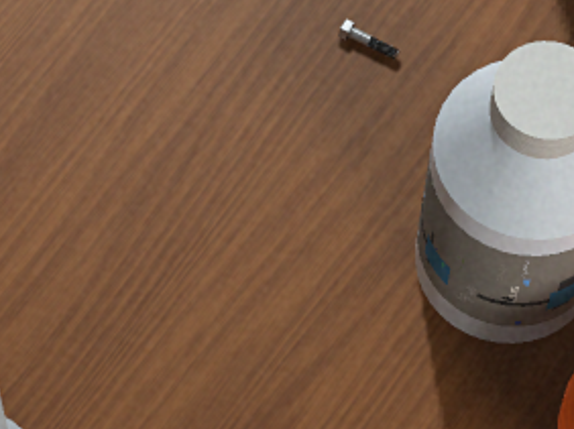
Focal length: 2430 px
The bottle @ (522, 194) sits 68.1 centimeters from the camera.
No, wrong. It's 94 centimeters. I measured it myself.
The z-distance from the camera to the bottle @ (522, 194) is 94 centimeters.
